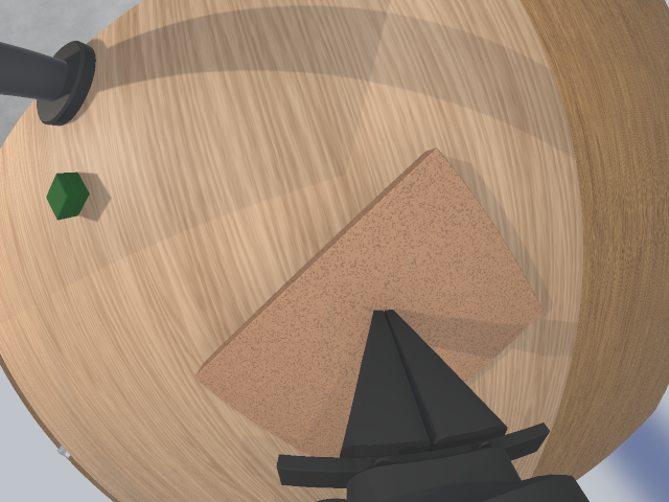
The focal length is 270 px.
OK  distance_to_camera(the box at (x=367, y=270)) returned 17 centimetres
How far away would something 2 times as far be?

34 centimetres.

